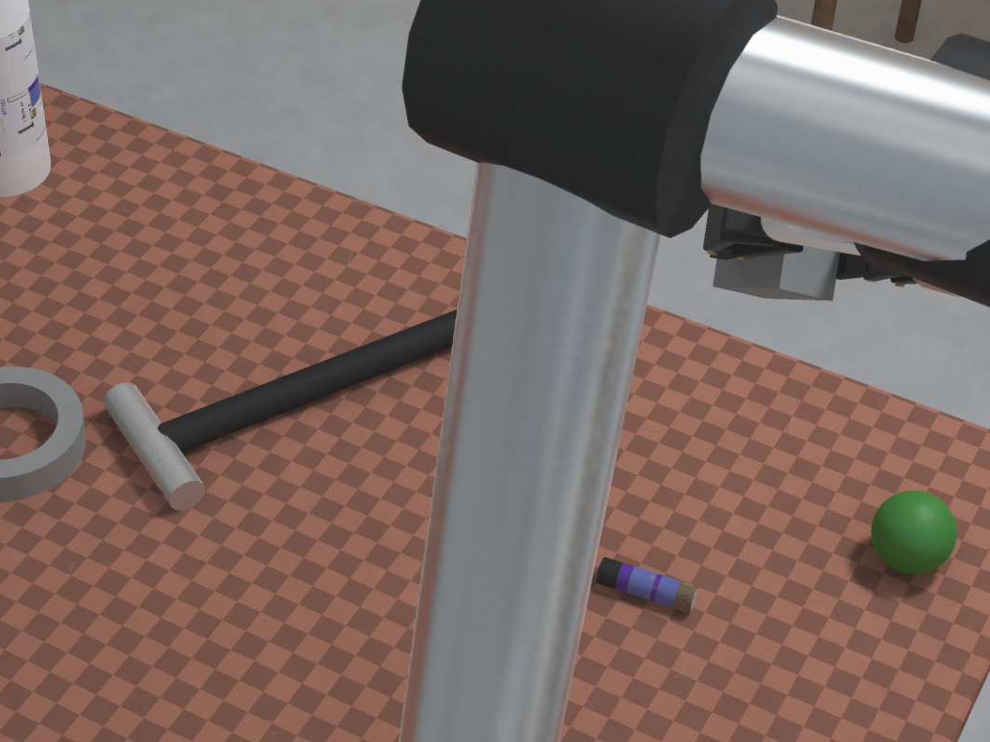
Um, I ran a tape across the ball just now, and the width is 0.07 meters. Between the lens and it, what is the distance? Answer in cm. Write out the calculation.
Physical size = 7.0 cm (your figure)
Edge pixels: (872, 532), (956, 532)
Size in the image = 956 - 872 = 84 px
Focal length: about 2090 px
Depth = focal length * physical size / size in the image = 2090 * 7.0 / 84 = 174.2 cm
